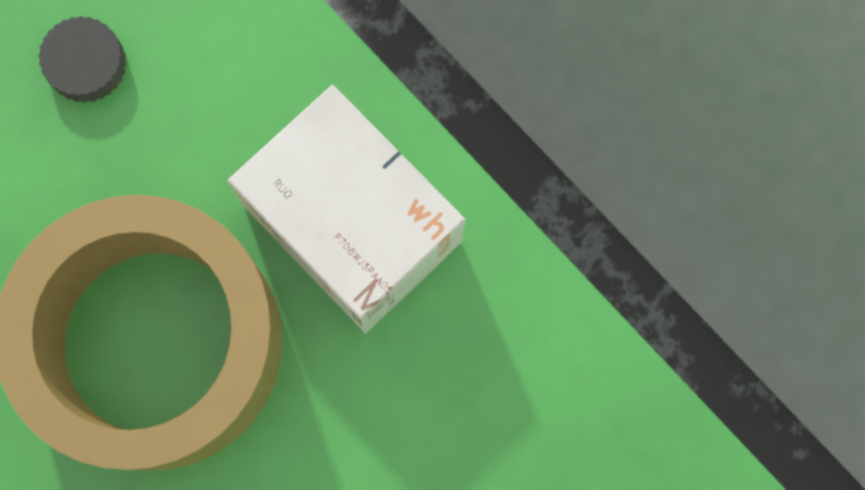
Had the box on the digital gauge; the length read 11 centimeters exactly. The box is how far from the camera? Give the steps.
Physical span = 11.0 cm (your figure)
Opposite edges: (278, 134), (419, 281)
Span in the image = sqrt((419 - 278)^2 + (281 - 134)^2) = 204 px
Focal length ≈ 1330 px
Depth = focal length * physical span / span in the image = 1330 * 11.0 / 204 = 71.7 cm
